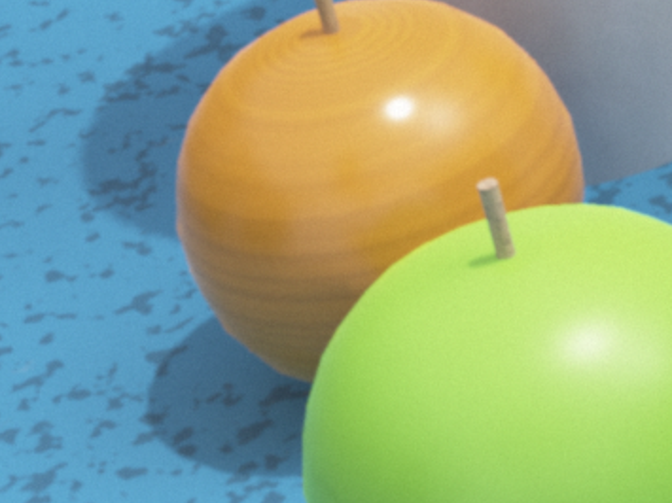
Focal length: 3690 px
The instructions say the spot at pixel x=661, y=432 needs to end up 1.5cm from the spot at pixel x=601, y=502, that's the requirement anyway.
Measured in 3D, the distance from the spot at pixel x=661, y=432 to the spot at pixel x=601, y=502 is 1.1cm.
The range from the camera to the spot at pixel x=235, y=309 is 53.1cm.
